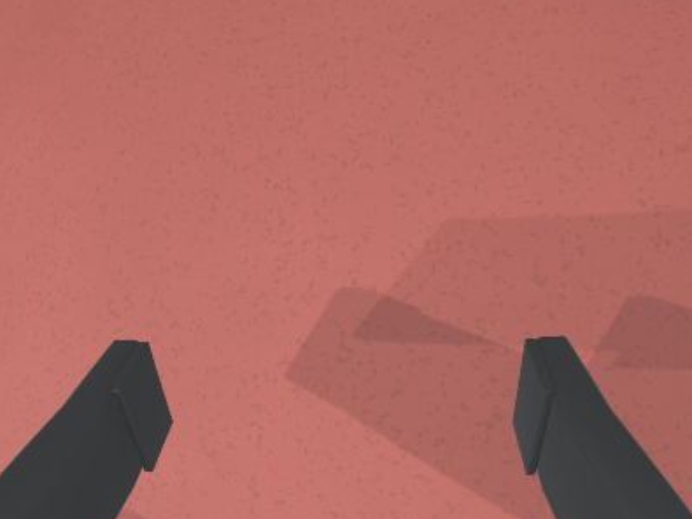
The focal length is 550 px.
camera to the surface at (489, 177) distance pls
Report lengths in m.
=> Roughly 0.123 metres.
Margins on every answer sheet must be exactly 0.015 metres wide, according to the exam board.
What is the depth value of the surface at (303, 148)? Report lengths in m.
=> Roughly 0.137 metres.
